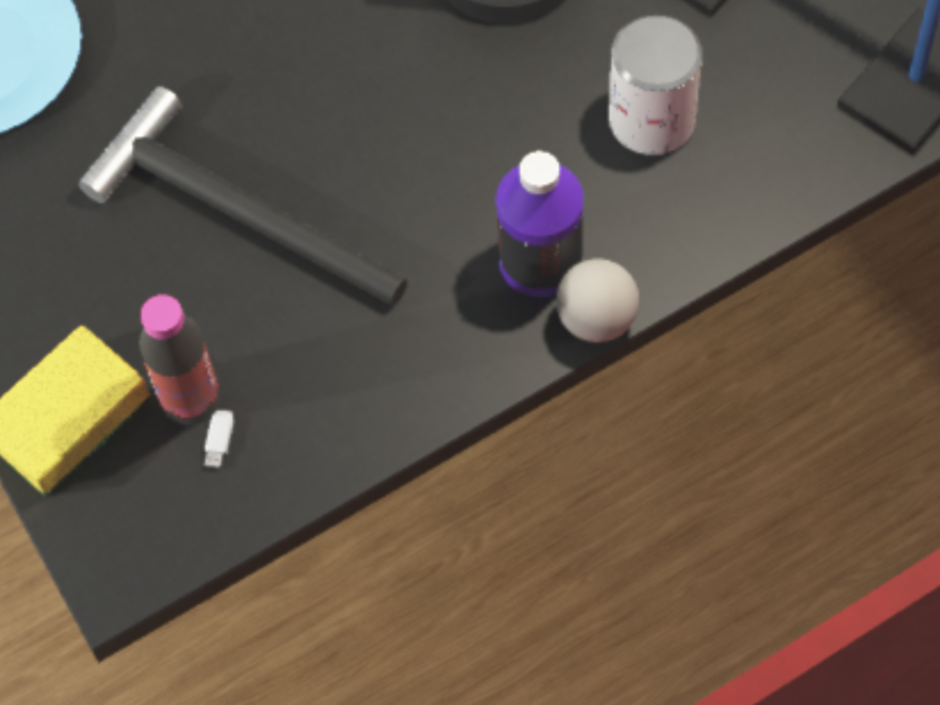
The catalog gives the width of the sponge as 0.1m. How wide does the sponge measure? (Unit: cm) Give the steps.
Real span = 10.0 cm (from the question)
There's nothing to calculate: the width is 10.0 cm.
